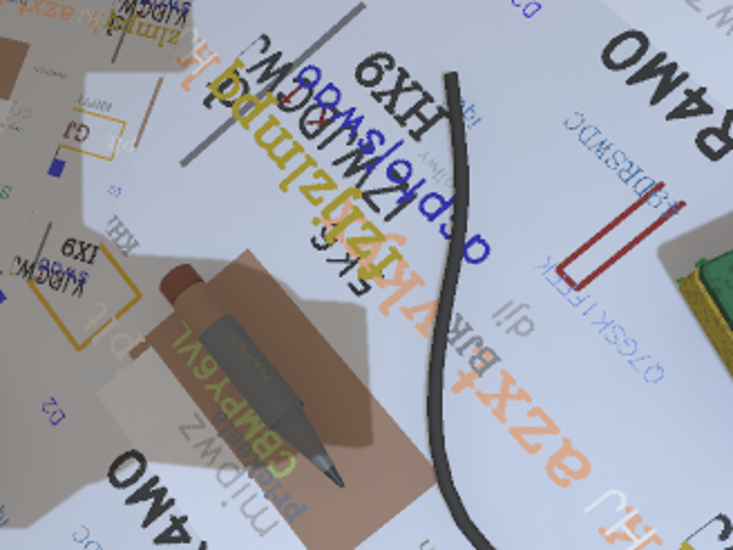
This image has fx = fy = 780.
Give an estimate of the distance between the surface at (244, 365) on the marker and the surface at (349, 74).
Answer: 109 millimetres.
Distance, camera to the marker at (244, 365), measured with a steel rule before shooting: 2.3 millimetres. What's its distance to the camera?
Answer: About 248 millimetres, going by the photo. Is 2.3 millimetres a typo?
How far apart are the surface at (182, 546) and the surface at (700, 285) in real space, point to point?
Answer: 176 millimetres.
